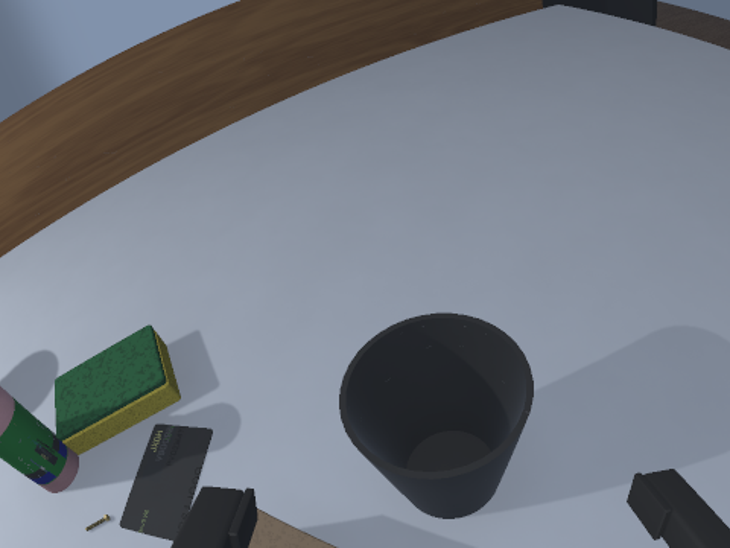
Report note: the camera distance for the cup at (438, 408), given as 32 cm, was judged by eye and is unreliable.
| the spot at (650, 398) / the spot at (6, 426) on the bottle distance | 42 cm. |
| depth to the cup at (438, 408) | 26 cm. |
